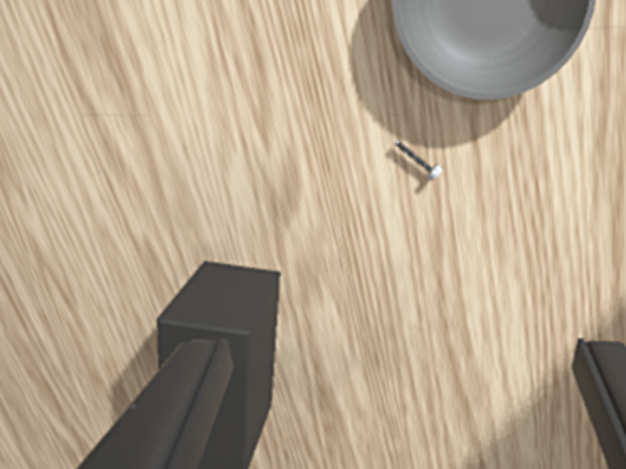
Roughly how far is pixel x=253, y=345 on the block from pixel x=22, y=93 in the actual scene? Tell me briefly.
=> roughly 7.7 inches
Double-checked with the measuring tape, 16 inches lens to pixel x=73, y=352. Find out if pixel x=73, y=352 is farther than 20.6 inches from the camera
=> no
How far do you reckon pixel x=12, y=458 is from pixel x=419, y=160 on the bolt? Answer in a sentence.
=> I get 15.6 inches.
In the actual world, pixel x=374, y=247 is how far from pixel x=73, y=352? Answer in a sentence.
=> I get 9 inches.
